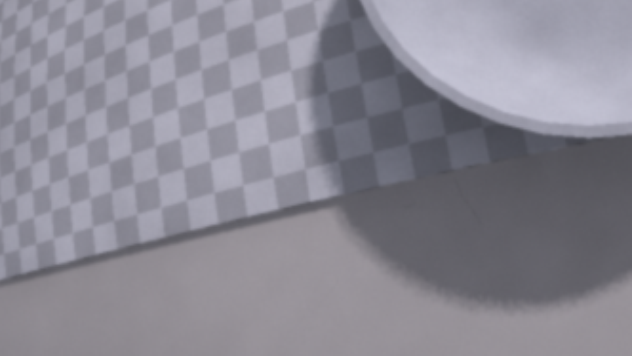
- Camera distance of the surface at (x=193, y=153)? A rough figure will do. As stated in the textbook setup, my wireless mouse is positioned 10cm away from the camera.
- The surface at (x=193, y=153) is at a depth of 21cm.
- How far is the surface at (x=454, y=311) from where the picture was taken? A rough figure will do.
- The depth at the surface at (x=454, y=311) is 17cm.
